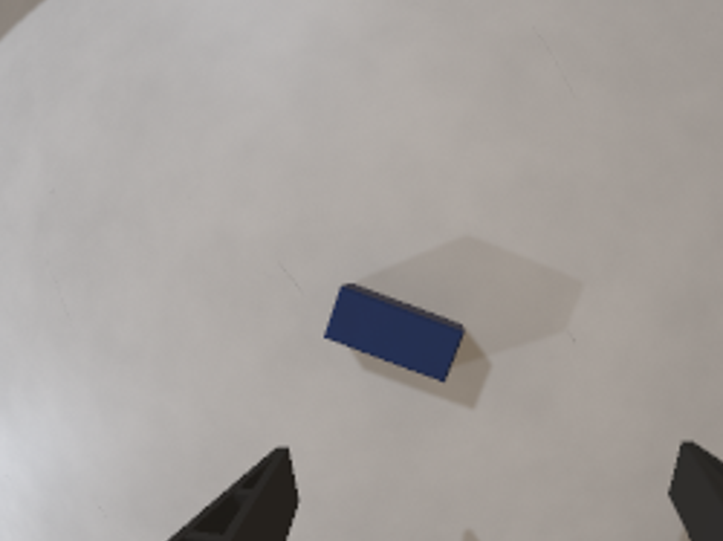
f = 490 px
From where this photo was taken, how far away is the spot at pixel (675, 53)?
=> ~7 inches
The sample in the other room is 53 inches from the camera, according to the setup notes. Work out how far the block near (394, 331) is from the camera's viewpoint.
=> ~7 inches
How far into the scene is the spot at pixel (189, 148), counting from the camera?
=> ~9 inches
